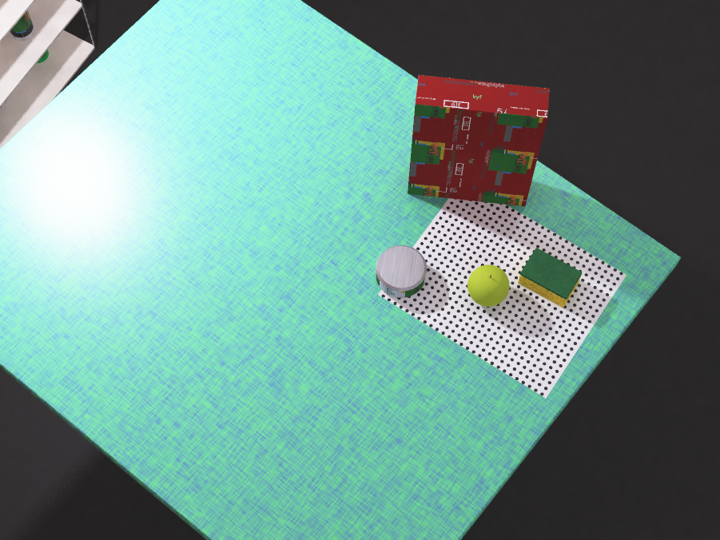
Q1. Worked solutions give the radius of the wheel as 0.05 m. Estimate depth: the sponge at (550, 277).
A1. ~2.23 m.

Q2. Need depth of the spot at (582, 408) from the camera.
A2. ~3.05 m.

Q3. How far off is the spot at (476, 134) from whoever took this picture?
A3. ~2.14 m.

